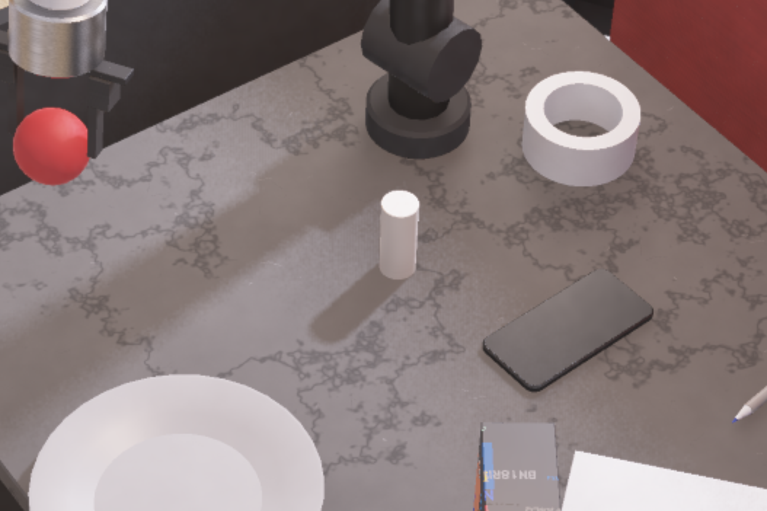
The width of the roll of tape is 0.11 m.
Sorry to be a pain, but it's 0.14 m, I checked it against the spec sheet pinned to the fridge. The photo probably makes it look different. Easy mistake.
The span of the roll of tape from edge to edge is 0.14 m.
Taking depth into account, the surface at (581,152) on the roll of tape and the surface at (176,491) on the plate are 0.68 m apart.
